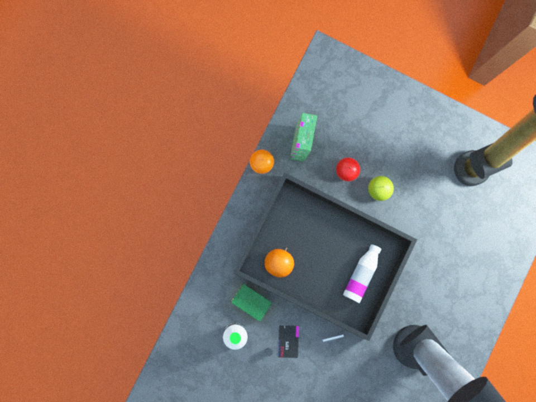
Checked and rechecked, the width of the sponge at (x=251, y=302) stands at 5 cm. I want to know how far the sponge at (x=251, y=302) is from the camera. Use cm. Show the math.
Physical span ≈ 5.0 cm (given)
Edges: (245, 311), (257, 293)
Apparent span = √((257 − 245)² + (311 − 293)²) = 22 px
Focal length ≈ 760 px
Distance from the camera = focal length × physical span ÷ apparent span = 760 × 5.0 ÷ 22 = 172.7 cm
